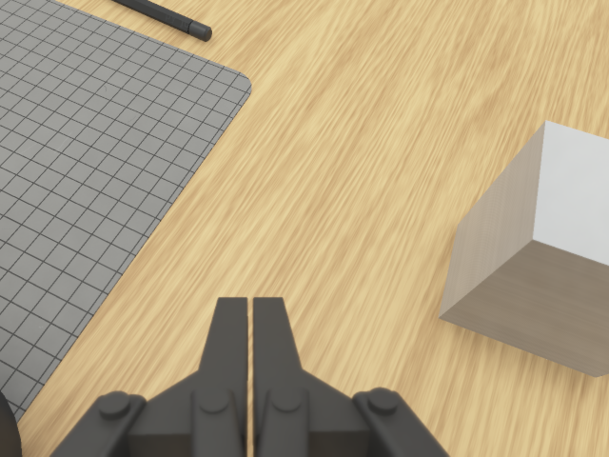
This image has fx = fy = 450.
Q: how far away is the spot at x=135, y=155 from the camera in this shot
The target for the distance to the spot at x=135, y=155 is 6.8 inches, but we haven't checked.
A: 7.5 inches
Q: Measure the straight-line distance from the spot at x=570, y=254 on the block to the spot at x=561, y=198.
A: 0.7 inches
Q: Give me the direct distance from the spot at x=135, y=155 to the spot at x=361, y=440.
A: 6.3 inches
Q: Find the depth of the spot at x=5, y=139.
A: 7.4 inches
